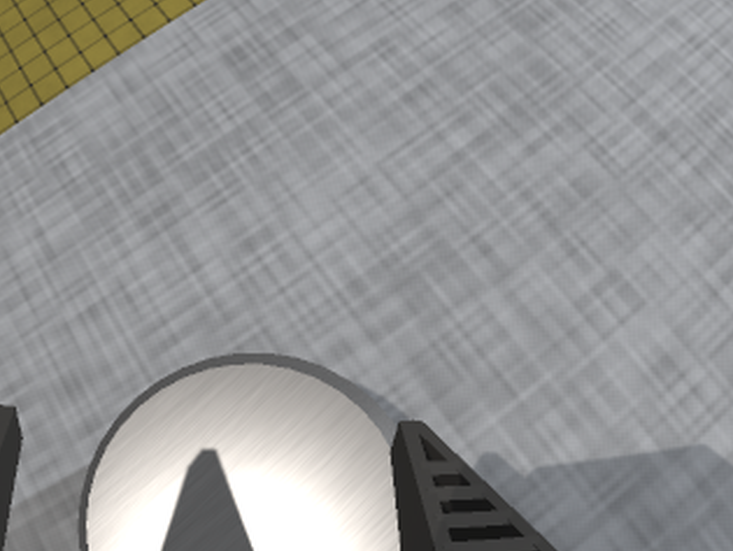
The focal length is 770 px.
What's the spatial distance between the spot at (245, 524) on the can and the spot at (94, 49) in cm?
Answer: 127
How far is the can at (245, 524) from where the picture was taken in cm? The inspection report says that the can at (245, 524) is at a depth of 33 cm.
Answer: 33
